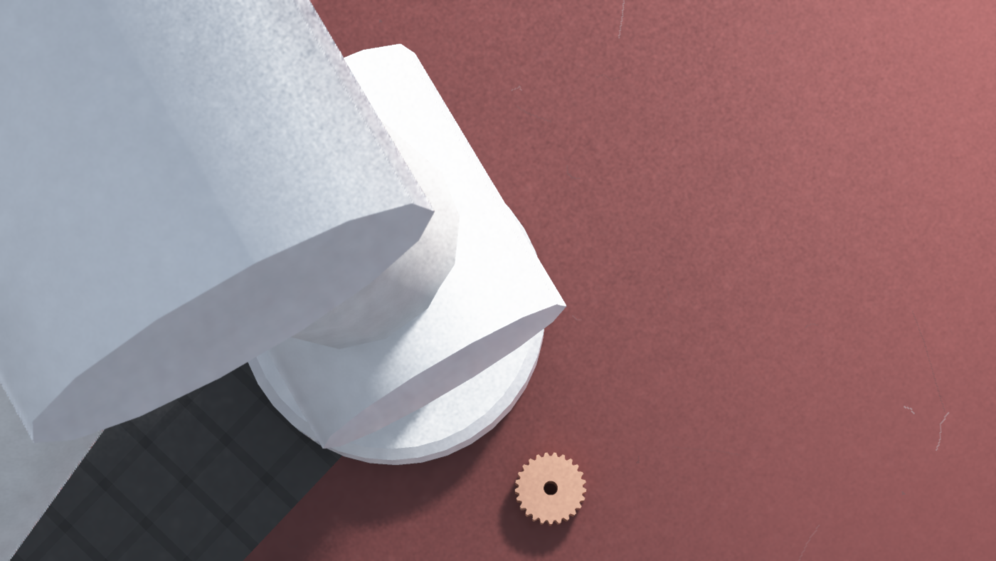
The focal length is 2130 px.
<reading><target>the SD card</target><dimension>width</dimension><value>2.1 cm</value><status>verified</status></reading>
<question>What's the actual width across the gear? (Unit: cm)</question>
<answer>About 2.7 cm.</answer>
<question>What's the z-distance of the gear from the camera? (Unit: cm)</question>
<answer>I'd estimate 83.7 cm.</answer>
